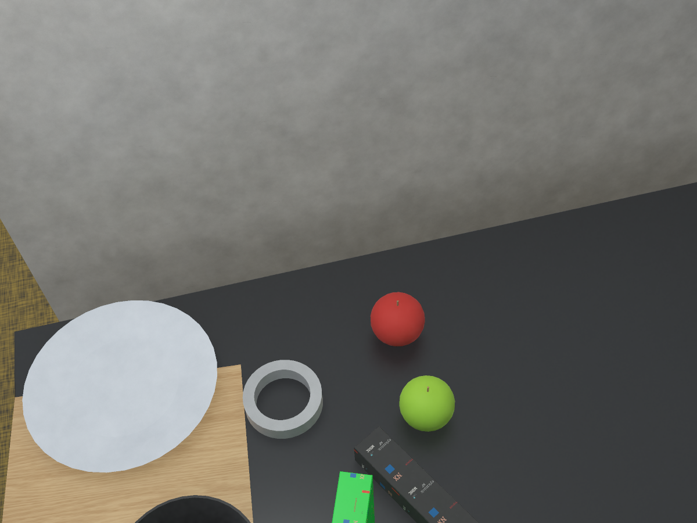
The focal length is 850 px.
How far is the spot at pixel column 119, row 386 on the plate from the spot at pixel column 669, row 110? approx. 1059 mm
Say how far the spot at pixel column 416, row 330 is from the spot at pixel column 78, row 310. approx. 718 mm
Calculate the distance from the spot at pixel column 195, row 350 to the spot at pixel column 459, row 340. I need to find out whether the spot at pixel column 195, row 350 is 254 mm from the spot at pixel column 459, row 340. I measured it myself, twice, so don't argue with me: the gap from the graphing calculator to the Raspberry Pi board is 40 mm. approx. 376 mm
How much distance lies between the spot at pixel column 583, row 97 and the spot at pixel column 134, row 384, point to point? approx. 873 mm
